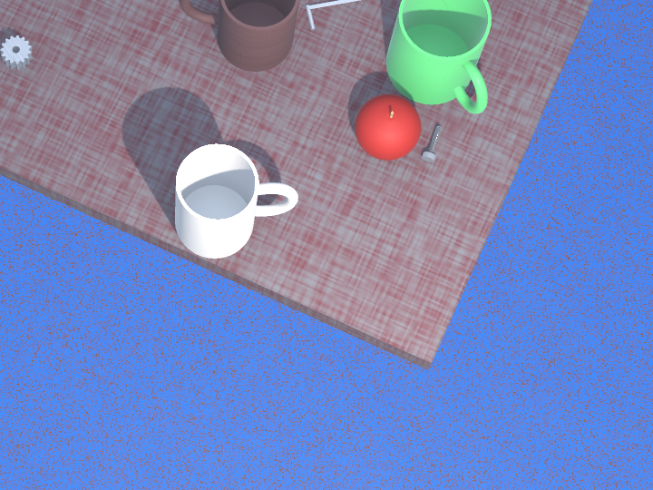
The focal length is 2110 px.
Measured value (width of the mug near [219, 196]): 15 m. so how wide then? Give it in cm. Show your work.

15 m can't be right, so I'll go by the picture.
Depth ≈ 183.4 cm
Edges: (177, 231), (255, 169)
Apparent size = √((255 − 177)² + (231 − 169)²) = 100 px
Physical size = depth × apparent size ÷ focal length = 183.4 × 100 ÷ 2110 = 8.7 cm
